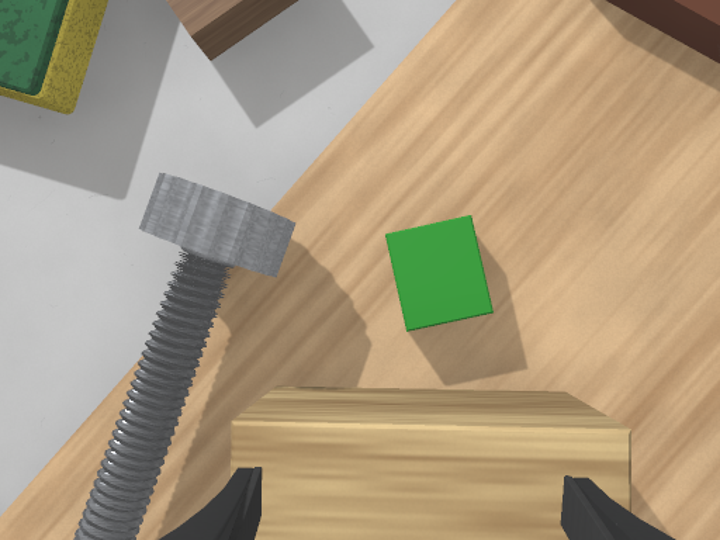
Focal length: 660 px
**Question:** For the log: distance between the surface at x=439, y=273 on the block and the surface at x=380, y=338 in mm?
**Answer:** A string stretched from the surface at x=439, y=273 on the block to the surface at x=380, y=338 would measure 36 mm.

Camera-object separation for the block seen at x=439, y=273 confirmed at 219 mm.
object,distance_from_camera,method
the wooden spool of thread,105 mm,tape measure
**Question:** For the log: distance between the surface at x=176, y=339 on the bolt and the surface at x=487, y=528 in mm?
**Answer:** Measured point to point, the surface at x=176, y=339 on the bolt and the surface at x=487, y=528 are 109 mm apart.

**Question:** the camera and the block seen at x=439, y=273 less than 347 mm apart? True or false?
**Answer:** True

